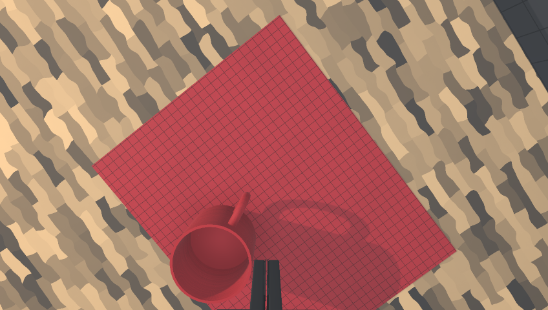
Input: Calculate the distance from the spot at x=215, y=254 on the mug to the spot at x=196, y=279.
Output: Roughly 2.1 inches in a straight line.
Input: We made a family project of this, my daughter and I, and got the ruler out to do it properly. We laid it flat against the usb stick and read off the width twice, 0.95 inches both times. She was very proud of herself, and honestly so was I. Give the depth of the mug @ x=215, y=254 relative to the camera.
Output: Roughly 18.6 inches from the viewpoint.
